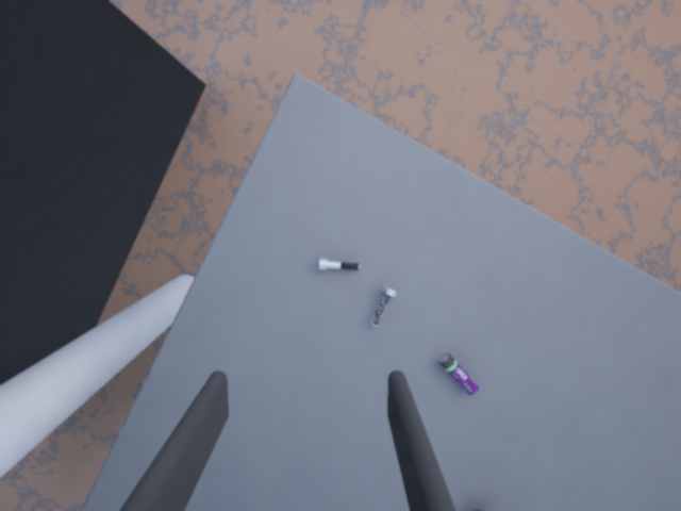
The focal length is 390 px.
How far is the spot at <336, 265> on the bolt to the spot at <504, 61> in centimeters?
98.4
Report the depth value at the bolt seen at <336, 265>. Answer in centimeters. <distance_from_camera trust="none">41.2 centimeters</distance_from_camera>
38.7
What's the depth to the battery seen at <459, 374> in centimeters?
40.7
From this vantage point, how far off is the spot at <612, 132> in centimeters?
111.9
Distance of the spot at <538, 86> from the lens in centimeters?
109
